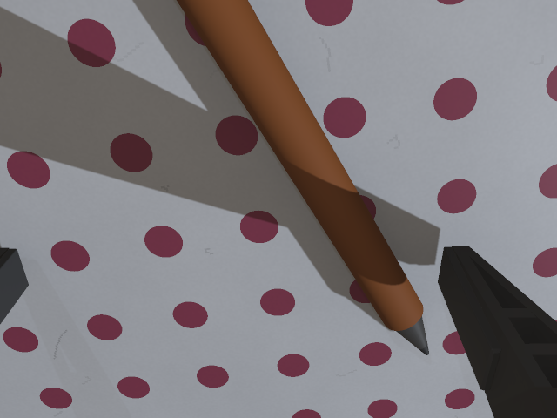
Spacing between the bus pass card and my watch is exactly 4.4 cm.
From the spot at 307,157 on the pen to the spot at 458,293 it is 4.3 cm.
